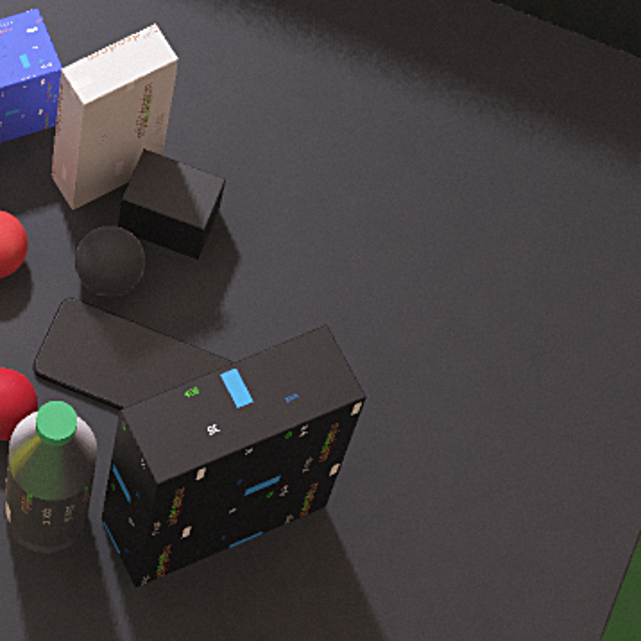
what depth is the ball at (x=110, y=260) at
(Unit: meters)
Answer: Approximately 2.34 metres.
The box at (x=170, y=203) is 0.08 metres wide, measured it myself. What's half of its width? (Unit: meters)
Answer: It works out to 0.04 metres.
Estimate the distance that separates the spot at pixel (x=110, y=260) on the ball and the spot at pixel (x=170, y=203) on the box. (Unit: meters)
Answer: It comes to 0.08 metres.
